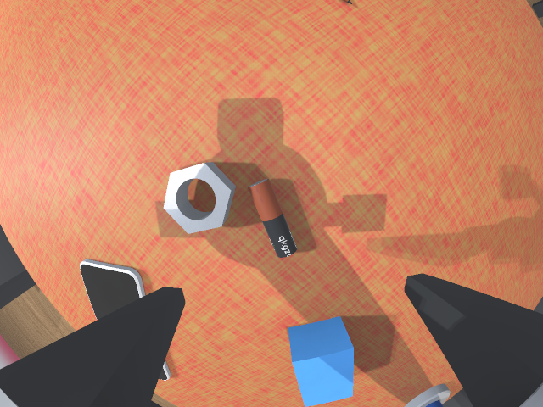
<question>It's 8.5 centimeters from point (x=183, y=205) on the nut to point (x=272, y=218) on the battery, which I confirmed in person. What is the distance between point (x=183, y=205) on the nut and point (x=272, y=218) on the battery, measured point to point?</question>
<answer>8.5 centimeters</answer>
